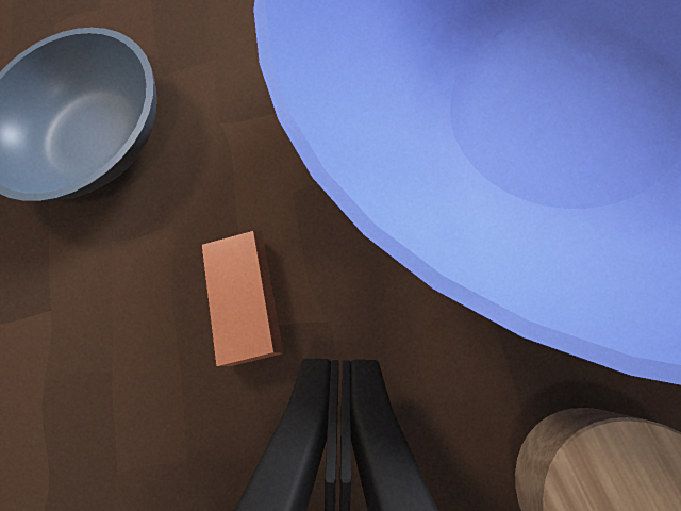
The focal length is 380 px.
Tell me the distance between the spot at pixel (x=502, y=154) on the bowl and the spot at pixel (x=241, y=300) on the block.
Measured in 3D, the distance from the spot at pixel (x=502, y=154) on the bowl to the spot at pixel (x=241, y=300) on the block is 104 mm.

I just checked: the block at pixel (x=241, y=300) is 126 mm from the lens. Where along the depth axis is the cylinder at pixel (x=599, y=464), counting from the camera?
The camera sees the cylinder at pixel (x=599, y=464) at a depth of 89 mm.

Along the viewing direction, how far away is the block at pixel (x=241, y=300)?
Relative to the camera, the block at pixel (x=241, y=300) sits at a depth of 126 mm.

